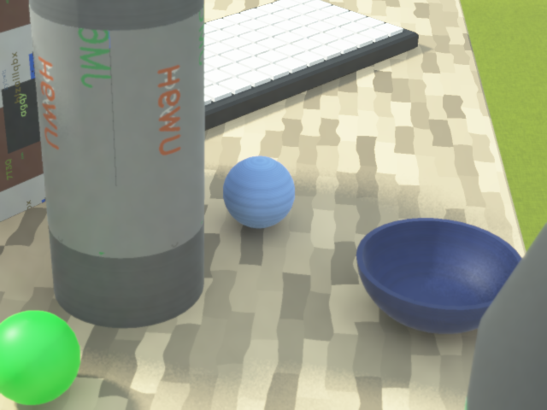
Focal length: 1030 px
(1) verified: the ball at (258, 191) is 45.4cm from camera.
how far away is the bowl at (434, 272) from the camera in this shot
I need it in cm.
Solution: 43.8cm
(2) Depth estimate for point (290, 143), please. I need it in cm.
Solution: 55.3cm
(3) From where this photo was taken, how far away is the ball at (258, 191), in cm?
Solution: 45.4cm
